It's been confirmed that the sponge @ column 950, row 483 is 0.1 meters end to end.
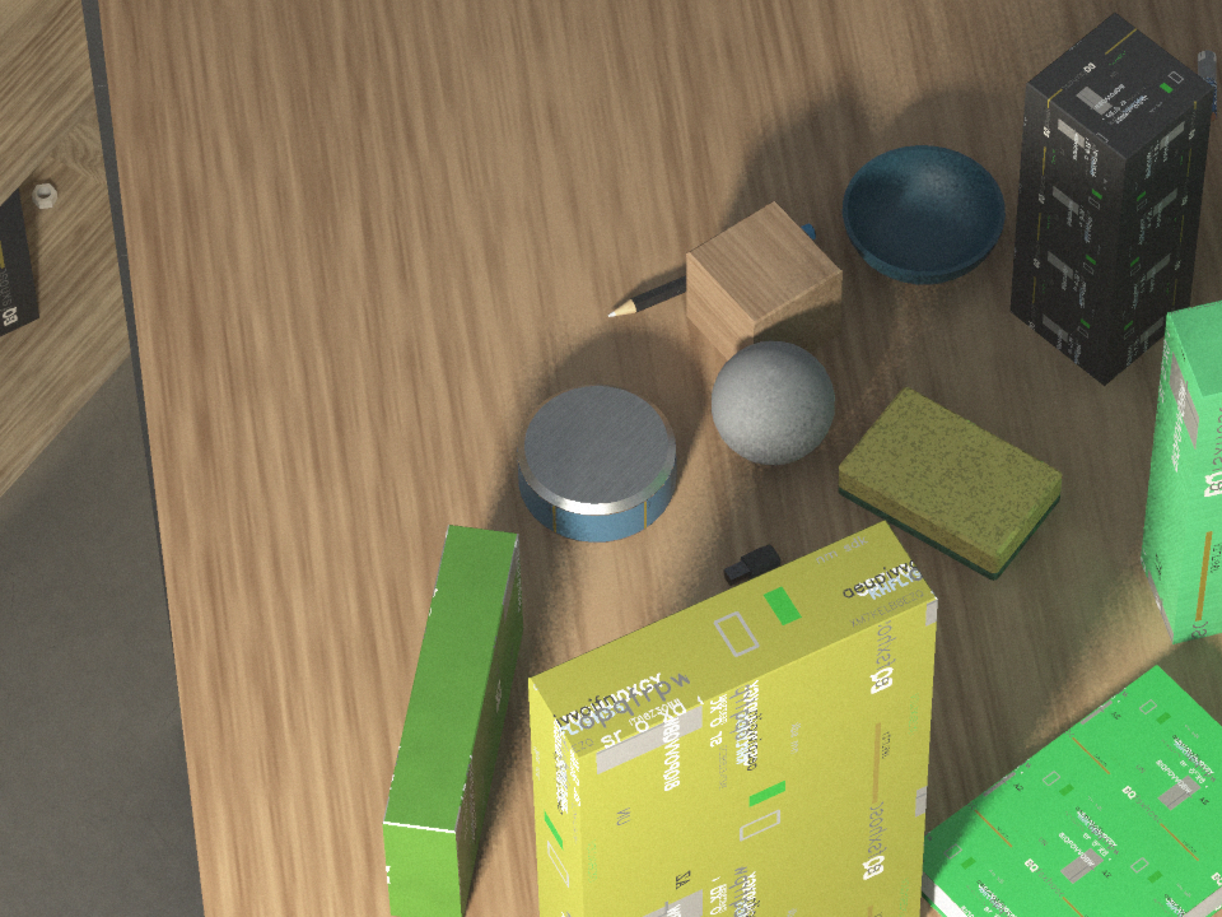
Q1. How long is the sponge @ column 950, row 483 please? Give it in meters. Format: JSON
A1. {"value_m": 0.1}

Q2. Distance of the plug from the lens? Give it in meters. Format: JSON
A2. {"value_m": 2.9}

